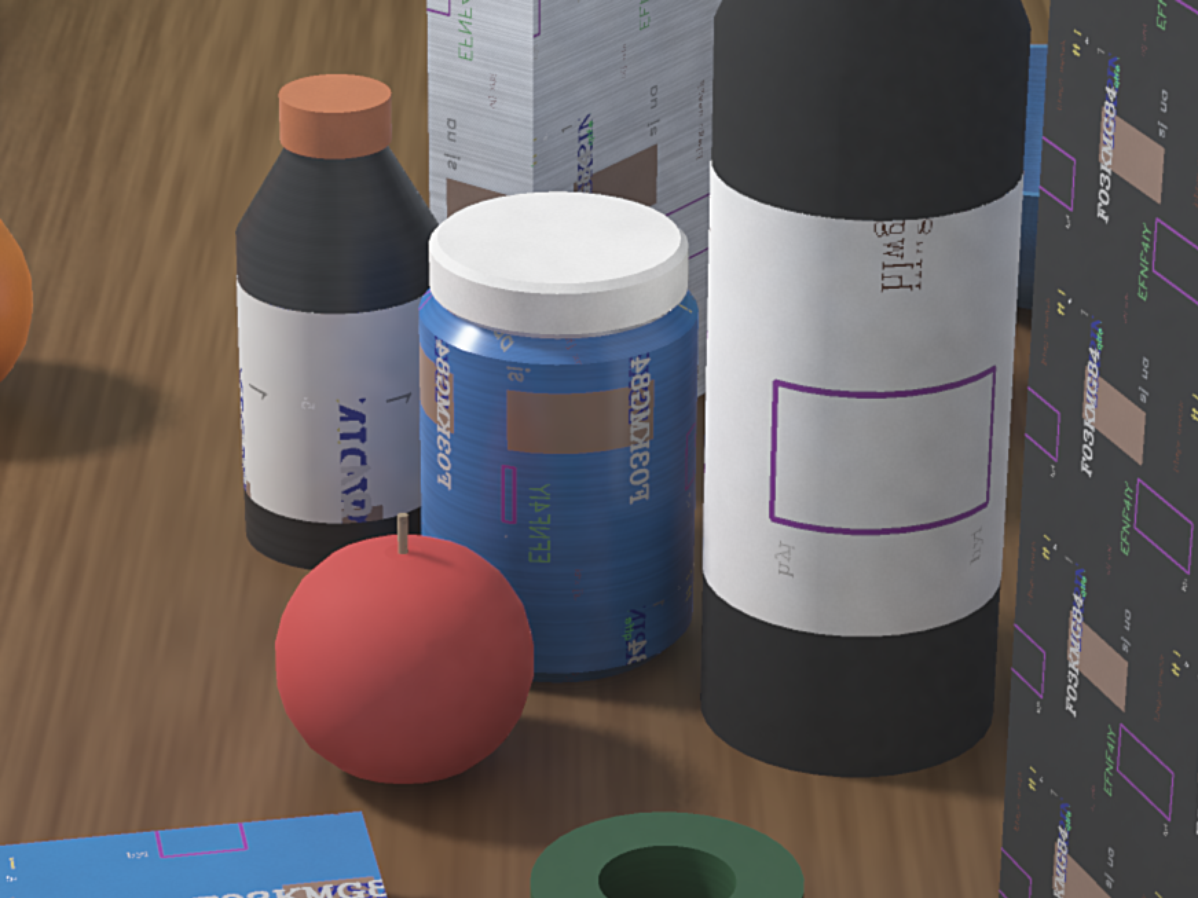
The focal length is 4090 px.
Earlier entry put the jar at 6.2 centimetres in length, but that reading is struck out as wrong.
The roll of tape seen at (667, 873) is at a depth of 96.1 centimetres.
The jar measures 7.1 centimetres across.
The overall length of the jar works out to 12.8 centimetres.
